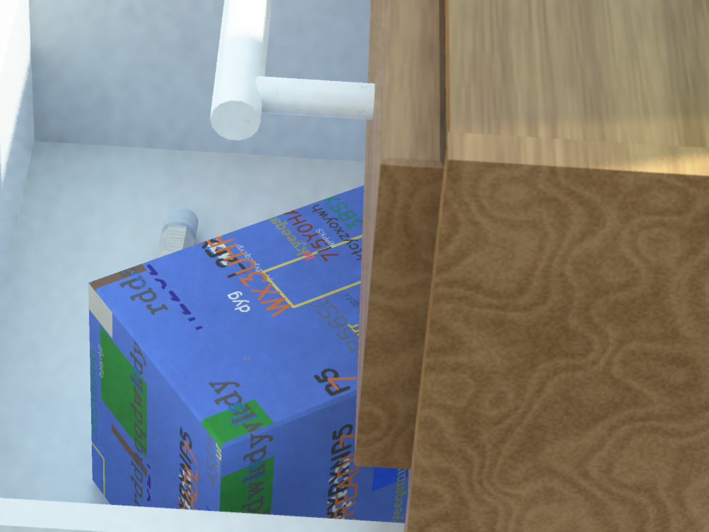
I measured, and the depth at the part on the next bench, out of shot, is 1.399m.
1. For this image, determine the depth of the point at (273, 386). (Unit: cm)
52.3 cm
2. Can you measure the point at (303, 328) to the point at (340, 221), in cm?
4.1 cm
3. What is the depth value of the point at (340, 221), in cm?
56.9 cm
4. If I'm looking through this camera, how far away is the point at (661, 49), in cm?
43.6 cm
